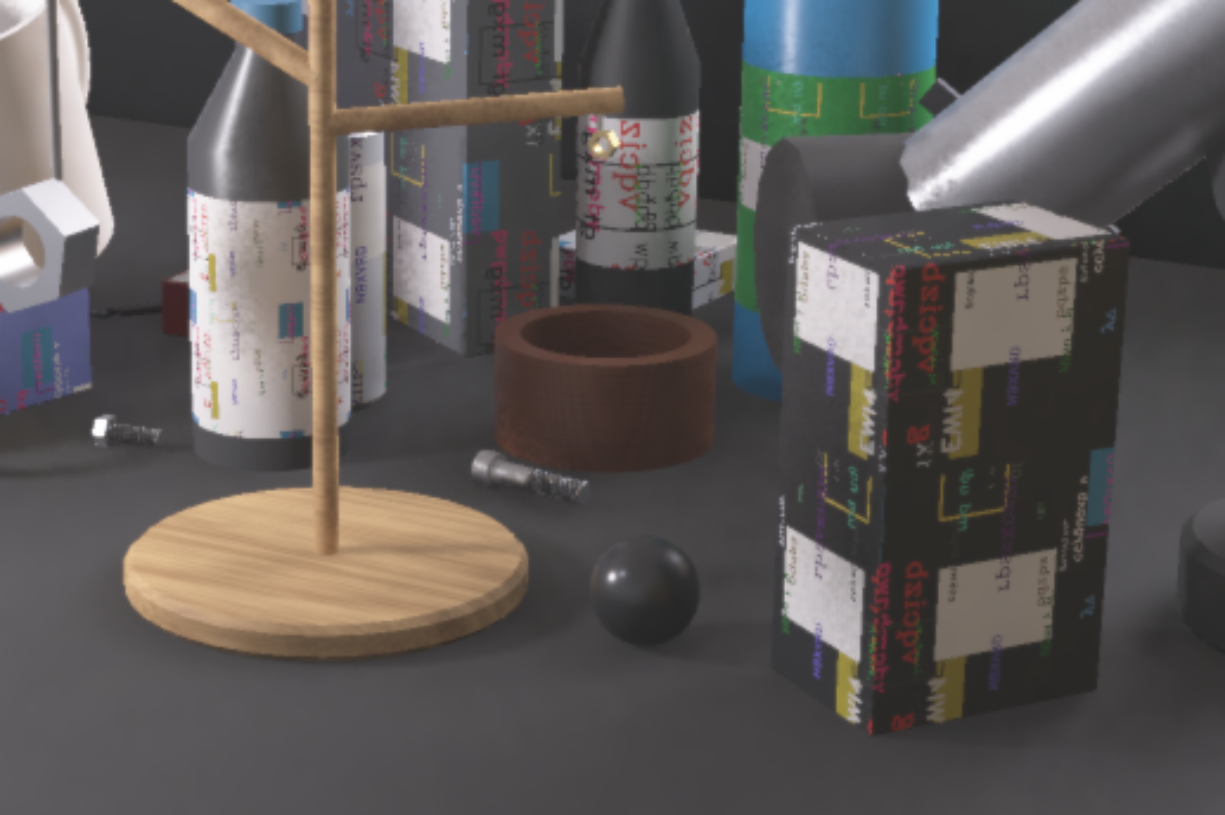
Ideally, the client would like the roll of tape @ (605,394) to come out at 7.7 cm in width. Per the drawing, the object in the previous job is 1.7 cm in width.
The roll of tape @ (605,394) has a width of 9.5 cm.
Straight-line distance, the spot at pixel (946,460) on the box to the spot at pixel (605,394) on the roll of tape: 28.4 cm.
